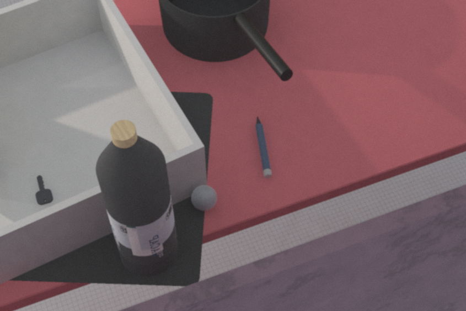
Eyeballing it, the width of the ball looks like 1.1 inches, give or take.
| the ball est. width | 1.5 inches |
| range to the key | 47.6 inches |
